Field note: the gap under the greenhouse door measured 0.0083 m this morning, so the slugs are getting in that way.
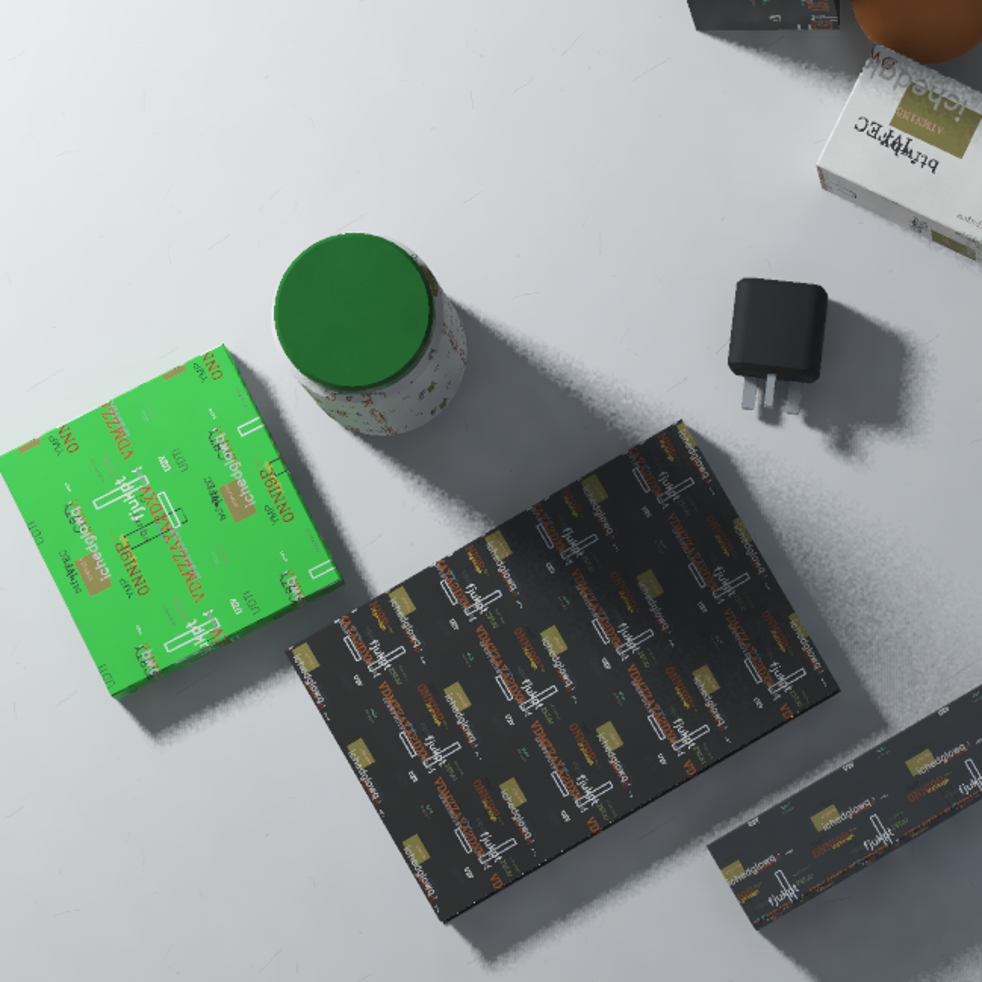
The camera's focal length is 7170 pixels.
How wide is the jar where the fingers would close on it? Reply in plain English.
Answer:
Edge to edge, the jar spans 0.08 m.
